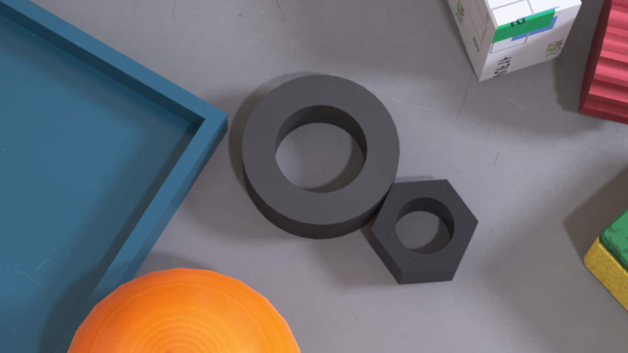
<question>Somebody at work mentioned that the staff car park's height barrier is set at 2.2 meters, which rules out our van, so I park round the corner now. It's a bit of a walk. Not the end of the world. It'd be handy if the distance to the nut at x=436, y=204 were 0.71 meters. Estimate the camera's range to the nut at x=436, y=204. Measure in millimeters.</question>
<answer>639</answer>
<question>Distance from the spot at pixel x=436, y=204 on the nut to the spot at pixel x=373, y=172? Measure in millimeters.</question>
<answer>25</answer>
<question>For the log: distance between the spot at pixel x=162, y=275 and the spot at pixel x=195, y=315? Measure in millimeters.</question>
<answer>24</answer>
